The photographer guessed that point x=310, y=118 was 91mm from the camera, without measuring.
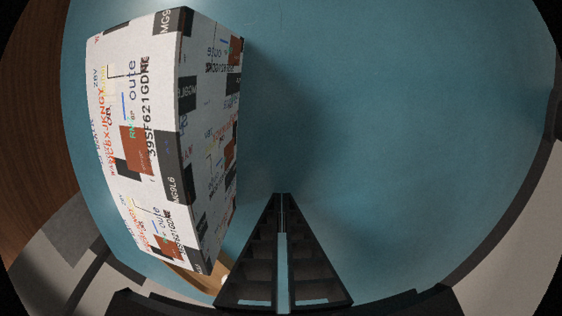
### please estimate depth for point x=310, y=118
98mm.

